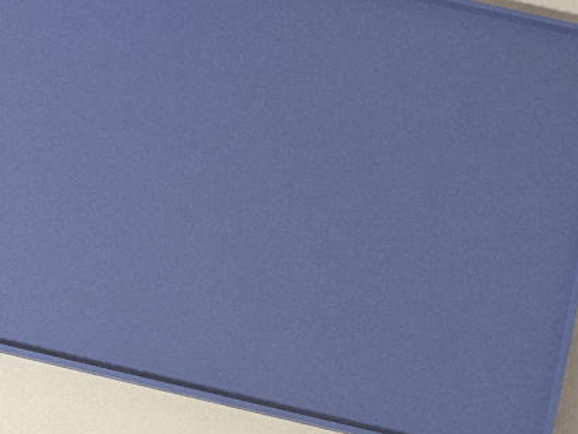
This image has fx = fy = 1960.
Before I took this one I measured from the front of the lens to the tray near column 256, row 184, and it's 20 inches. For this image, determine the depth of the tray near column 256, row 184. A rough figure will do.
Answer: The camera is 20 inches from the tray near column 256, row 184.
